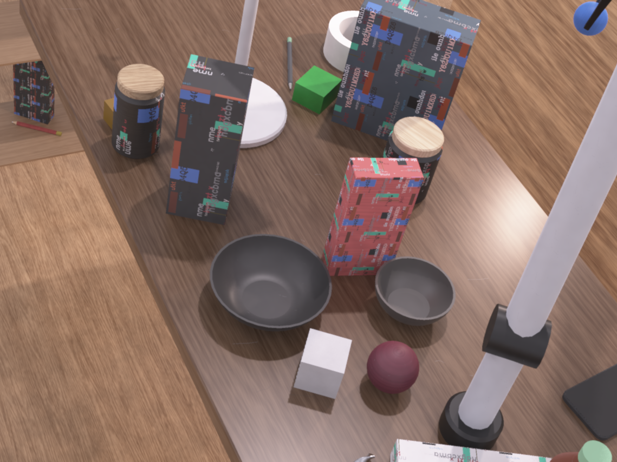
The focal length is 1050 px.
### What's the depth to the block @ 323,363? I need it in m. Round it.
1.2 m.

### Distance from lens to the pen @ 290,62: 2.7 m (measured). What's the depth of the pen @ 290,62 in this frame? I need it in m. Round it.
2.7 m.

